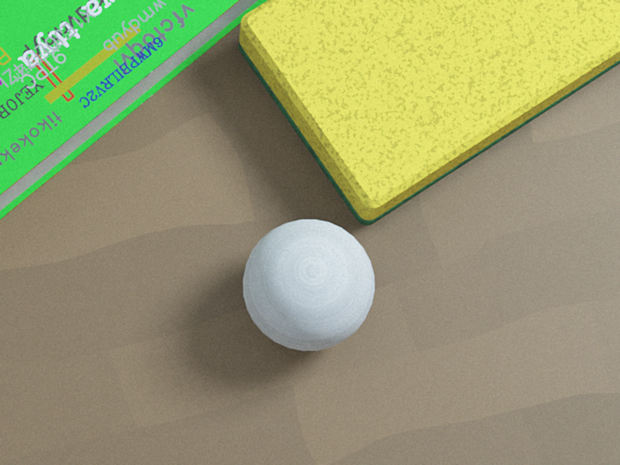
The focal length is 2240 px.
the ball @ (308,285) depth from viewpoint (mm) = 656
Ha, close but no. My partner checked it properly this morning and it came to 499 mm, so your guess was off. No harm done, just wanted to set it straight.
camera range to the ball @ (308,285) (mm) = 499
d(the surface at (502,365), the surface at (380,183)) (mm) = 53
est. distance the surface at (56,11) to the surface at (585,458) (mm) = 162
